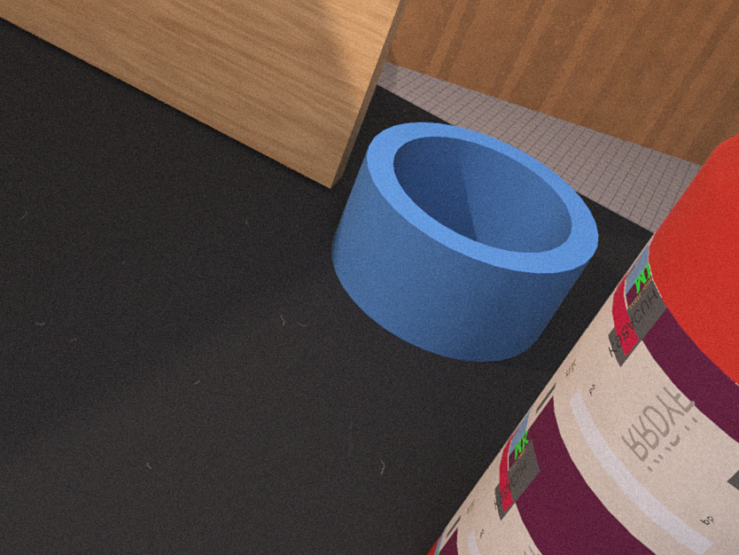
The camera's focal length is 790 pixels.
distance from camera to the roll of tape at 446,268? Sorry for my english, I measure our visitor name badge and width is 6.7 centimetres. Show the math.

Physical span: about 9.1 cm
Edges: (350, 192), (566, 294)
Span in the image = sqrt((566 - 350)^2 + (294 - 192)^2) = 239 px
Distance = focal length * physical span / span in the image = 790 * 9.1 / 239 = 30.1 cm
